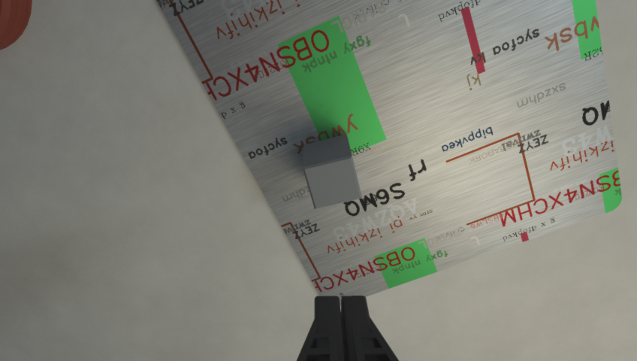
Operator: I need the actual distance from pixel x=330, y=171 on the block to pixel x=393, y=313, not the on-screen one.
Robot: Roughly 18.1 centimeters.
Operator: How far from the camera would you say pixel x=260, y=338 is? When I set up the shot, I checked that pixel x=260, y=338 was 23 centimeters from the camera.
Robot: 23 centimeters.
